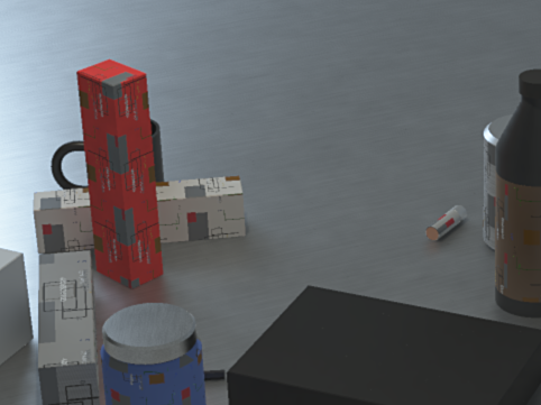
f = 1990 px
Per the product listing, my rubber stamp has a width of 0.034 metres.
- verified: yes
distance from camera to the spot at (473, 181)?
1.89 metres
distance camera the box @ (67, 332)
1.58 metres
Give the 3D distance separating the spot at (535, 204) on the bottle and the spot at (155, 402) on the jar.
0.39 metres
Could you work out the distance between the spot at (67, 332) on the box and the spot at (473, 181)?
0.48 metres
